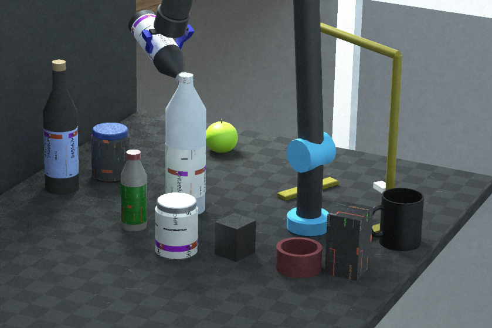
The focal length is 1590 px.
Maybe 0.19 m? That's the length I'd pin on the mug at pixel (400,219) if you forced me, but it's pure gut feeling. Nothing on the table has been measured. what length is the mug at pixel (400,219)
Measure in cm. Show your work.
Distance ~ 337.2 cm
Edges: (395, 250), (399, 187)
Span in pixels = sqrt((399 - 395)**2 + (250 - 187)**2) = 63 px
Real span = distance * span in pixels / focal length = 337.2 * 63 / 1590 = 13.4 cm
